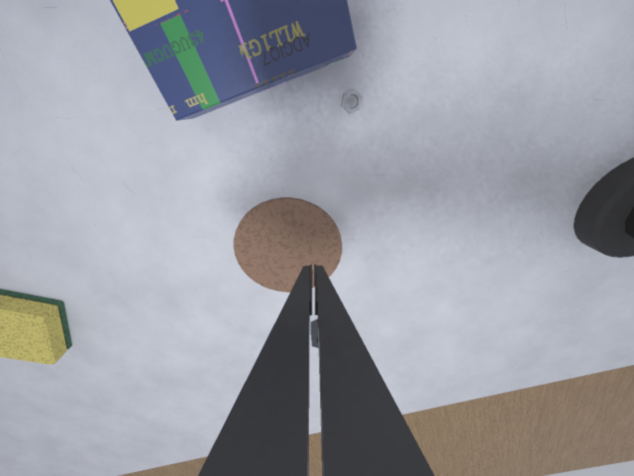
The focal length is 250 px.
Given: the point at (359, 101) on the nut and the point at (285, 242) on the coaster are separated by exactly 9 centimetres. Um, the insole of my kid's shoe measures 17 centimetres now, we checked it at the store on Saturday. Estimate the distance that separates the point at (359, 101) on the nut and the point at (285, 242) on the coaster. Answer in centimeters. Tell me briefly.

It comes to 9 cm.

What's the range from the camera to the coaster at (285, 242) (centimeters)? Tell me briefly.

16 cm.

